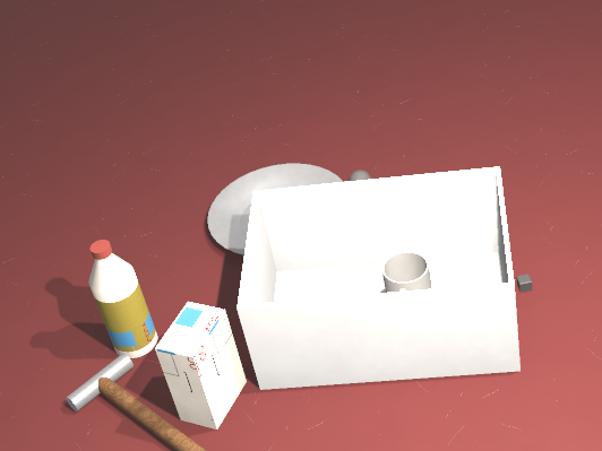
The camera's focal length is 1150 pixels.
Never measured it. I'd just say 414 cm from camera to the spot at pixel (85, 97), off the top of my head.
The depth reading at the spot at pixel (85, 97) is 240 cm.
